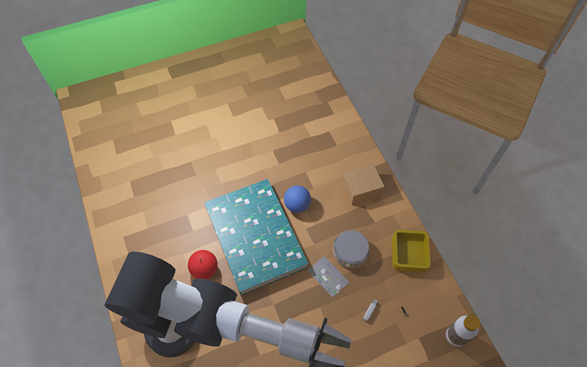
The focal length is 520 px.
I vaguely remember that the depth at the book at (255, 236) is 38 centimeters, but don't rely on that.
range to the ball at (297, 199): 123.9 centimeters
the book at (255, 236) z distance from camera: 122.8 centimeters
